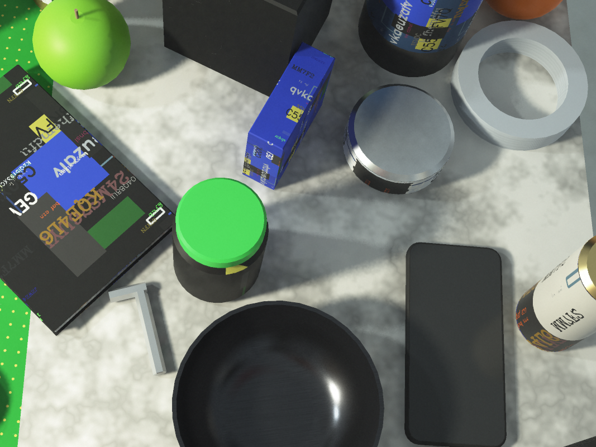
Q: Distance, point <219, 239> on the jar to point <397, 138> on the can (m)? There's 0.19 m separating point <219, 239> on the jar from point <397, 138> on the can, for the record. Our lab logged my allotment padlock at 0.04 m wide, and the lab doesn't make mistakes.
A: 0.19 m
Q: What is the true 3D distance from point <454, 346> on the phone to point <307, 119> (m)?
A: Roughly 0.208 m
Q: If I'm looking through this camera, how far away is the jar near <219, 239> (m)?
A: Roughly 0.642 m
